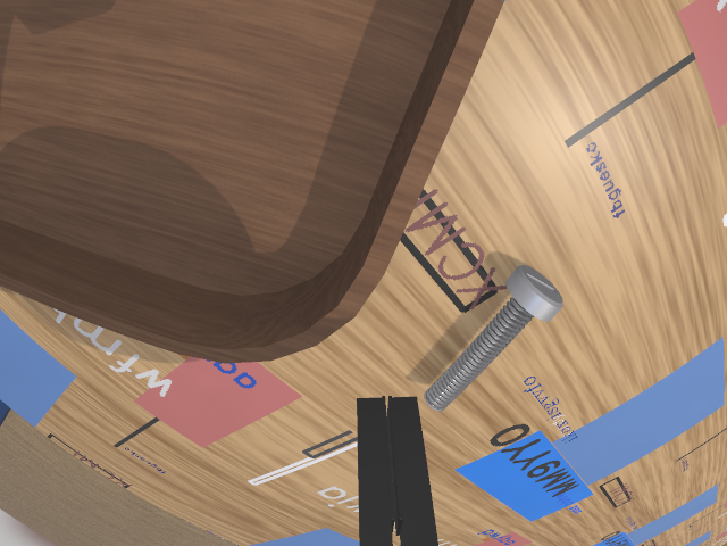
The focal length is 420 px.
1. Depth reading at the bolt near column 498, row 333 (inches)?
~4.9 inches
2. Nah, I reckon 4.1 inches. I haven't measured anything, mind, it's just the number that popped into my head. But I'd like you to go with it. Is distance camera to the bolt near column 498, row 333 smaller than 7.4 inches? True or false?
True
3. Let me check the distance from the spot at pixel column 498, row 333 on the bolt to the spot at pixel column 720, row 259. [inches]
~4.2 inches
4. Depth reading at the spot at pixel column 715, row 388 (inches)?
~6.7 inches
